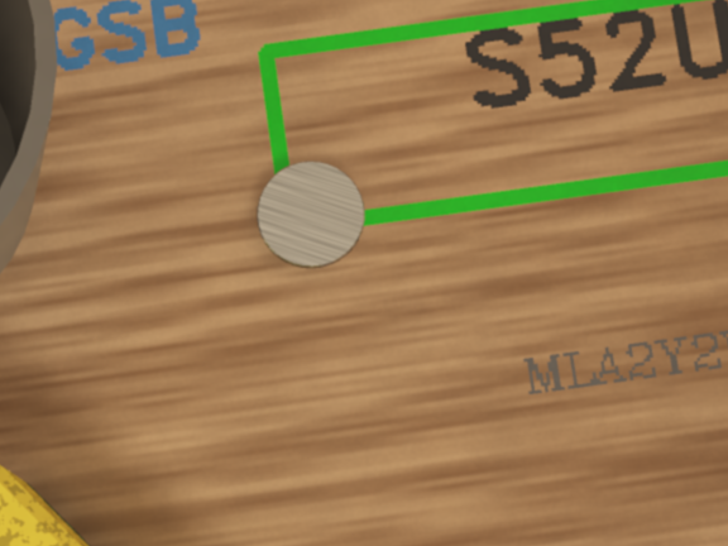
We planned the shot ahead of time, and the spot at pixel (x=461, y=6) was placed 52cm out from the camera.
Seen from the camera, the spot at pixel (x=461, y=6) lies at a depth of 52cm.
